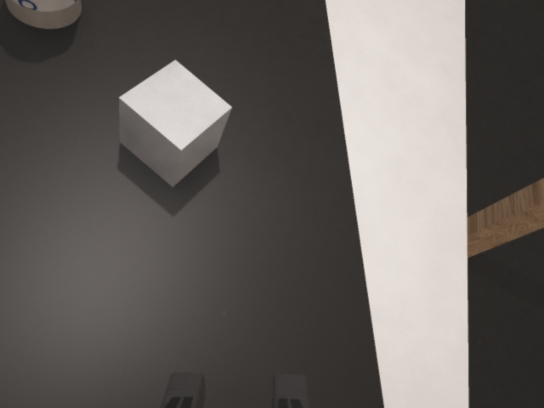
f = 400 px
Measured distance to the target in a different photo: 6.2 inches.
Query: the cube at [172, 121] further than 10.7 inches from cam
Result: no
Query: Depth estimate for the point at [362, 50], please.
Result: approximately 15.2 inches
